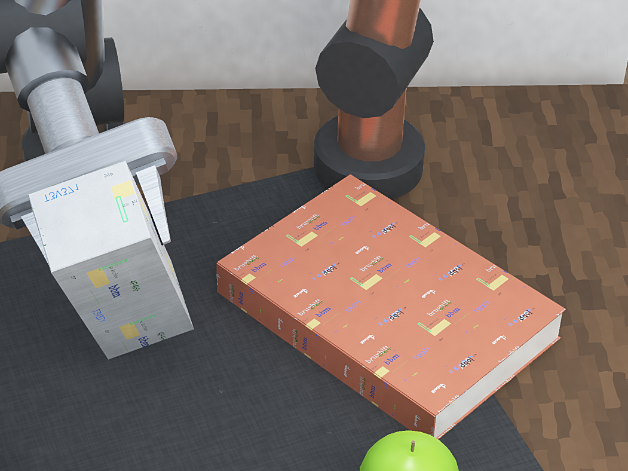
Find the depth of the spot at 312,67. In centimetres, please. 168.3
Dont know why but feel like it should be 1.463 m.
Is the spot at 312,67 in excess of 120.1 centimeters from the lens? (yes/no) Yes.
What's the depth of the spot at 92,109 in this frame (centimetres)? 144.7
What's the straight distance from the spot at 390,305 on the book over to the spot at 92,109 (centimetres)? 32.8
